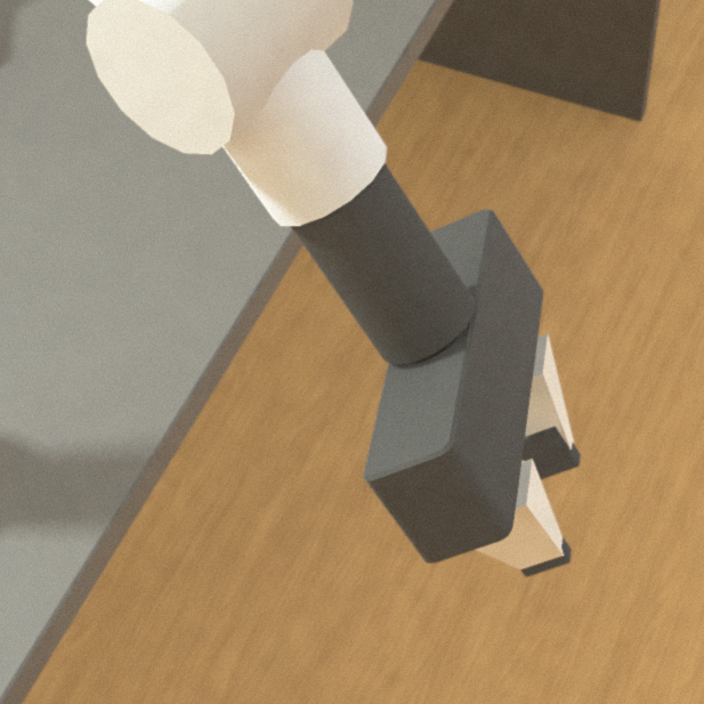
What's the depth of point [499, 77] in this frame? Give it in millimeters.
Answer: 2526 mm
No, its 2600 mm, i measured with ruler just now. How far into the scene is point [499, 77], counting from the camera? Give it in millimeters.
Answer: 2600 mm
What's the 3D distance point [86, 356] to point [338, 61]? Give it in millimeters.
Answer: 339 mm
